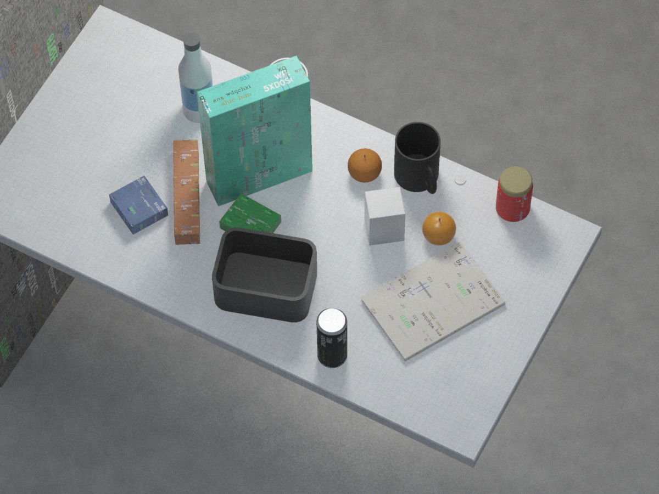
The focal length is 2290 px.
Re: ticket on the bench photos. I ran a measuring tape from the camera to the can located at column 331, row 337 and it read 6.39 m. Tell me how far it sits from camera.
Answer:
6.39 m
